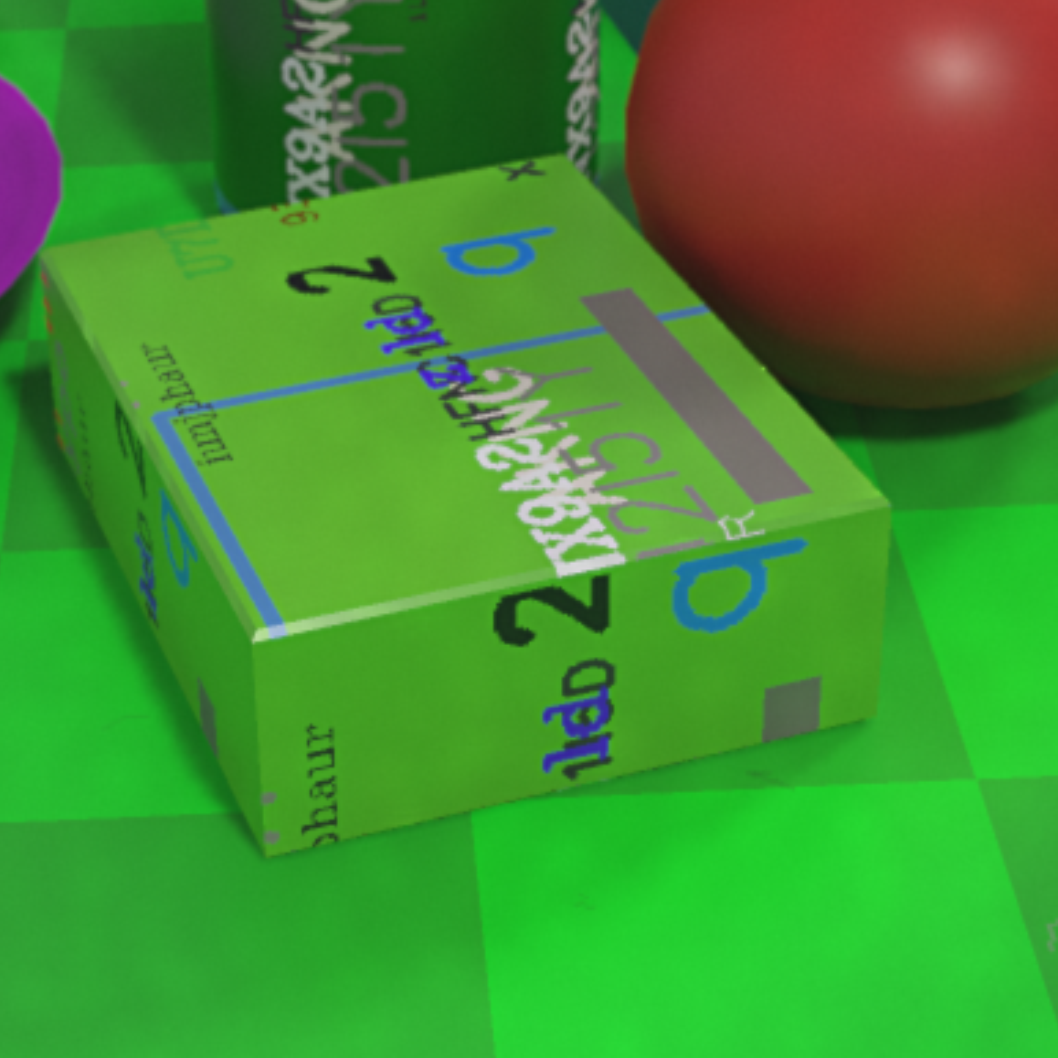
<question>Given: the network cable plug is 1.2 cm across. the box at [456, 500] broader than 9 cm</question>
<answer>No.</answer>
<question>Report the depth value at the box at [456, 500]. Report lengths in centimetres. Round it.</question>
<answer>Roughly 31 cm.</answer>
